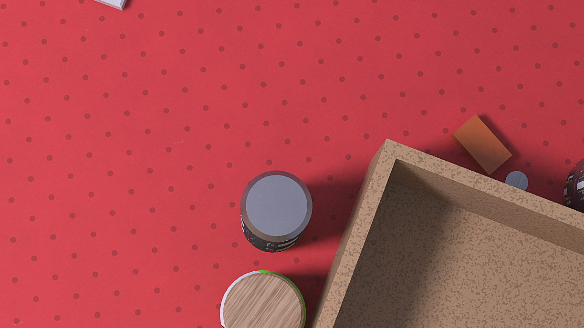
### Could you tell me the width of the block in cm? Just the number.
2.9

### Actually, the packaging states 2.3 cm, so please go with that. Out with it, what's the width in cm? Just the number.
2.3

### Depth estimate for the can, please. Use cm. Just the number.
74

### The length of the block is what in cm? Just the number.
3.7

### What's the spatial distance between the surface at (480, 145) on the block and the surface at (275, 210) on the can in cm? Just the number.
17.8

